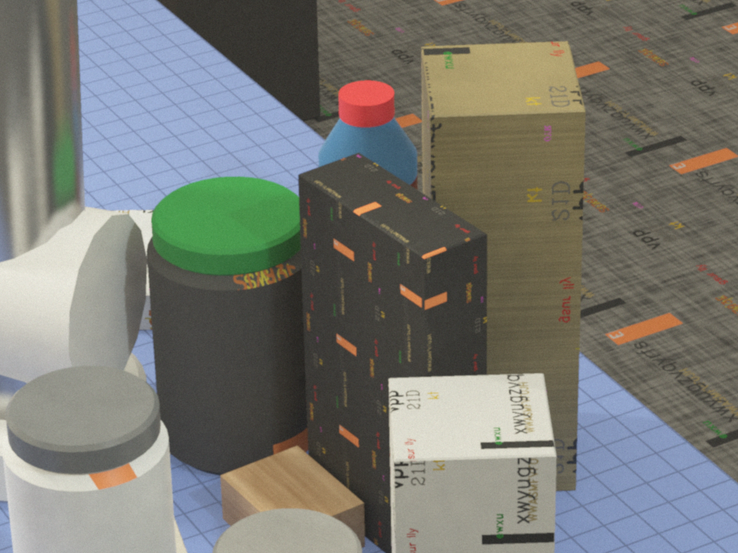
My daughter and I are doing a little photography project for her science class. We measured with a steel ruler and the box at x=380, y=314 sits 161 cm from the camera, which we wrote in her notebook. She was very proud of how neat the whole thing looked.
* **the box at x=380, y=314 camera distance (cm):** 161
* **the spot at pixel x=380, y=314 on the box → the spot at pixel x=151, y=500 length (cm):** 20
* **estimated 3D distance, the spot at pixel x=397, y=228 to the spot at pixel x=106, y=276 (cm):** 24
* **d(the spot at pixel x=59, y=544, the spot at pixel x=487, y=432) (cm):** 25
